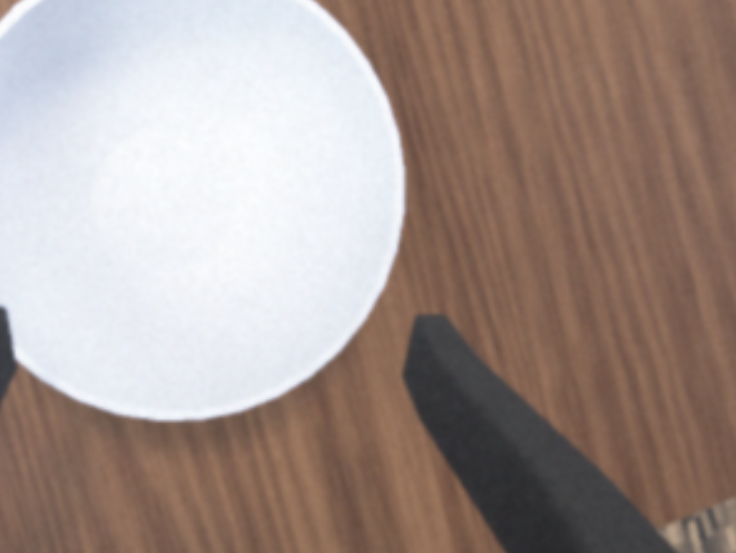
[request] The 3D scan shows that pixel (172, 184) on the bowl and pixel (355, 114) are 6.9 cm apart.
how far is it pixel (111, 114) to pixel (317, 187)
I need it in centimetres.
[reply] 7.7
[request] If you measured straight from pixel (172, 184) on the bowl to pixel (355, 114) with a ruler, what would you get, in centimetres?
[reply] 6.9
